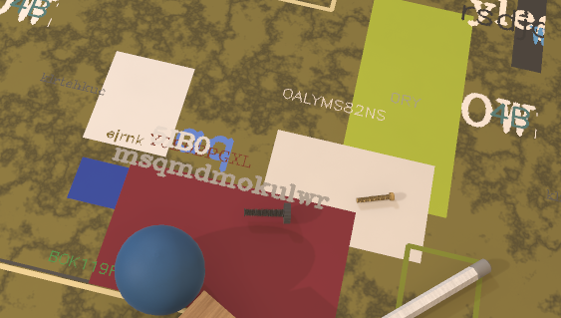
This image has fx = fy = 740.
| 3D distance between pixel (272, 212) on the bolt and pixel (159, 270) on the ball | 0.102 metres. |
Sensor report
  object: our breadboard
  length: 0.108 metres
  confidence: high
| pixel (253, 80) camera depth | 0.569 metres. |
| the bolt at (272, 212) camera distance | 0.511 metres. |
